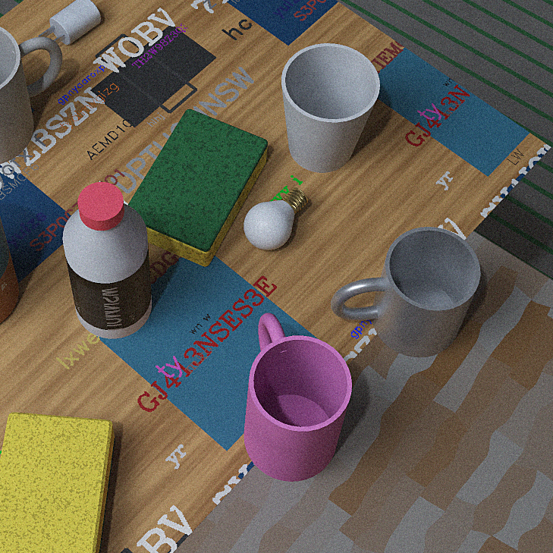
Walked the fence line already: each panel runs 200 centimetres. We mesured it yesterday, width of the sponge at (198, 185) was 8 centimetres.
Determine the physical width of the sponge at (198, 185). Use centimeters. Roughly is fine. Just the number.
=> 8
